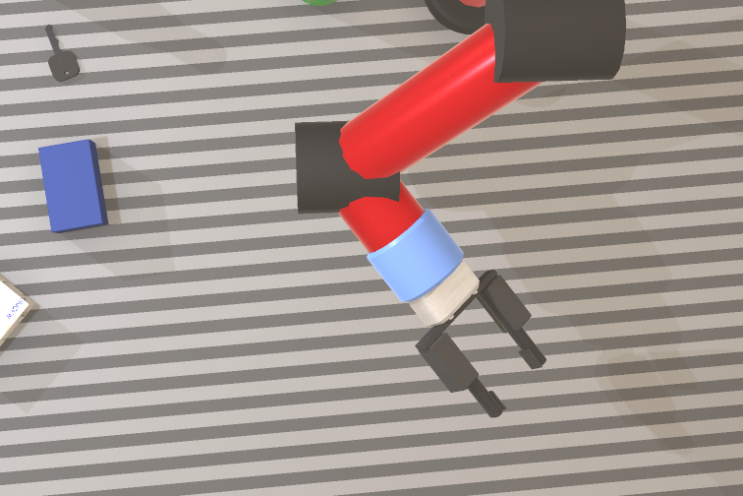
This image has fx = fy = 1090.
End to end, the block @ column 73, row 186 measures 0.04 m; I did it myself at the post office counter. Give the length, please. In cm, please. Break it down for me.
Actual span = 4.0 cm (given)
So the length is 4.0 cm.
